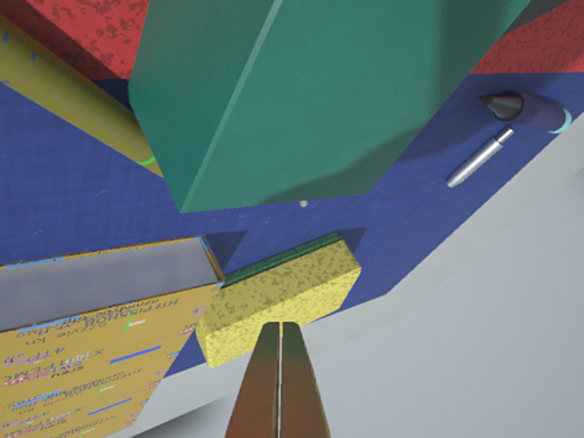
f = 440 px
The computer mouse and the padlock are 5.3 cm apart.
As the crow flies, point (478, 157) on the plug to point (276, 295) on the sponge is 15.6 cm.
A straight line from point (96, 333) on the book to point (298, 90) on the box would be 13.7 cm long.
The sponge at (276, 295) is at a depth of 24.8 cm.
